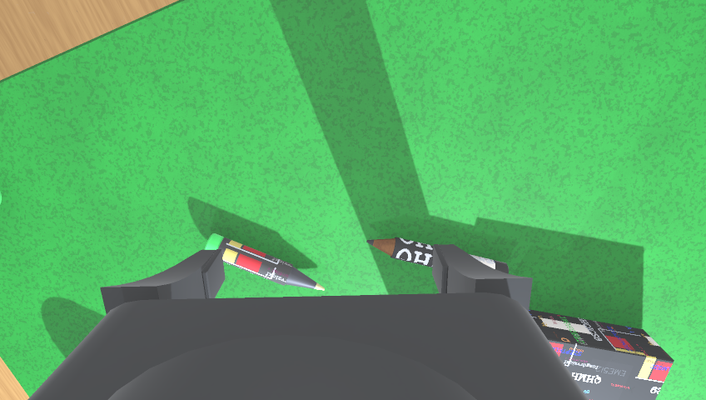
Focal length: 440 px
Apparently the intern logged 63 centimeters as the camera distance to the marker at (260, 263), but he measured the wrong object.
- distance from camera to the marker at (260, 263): 33 centimeters.
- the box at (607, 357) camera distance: 31.4 centimeters.
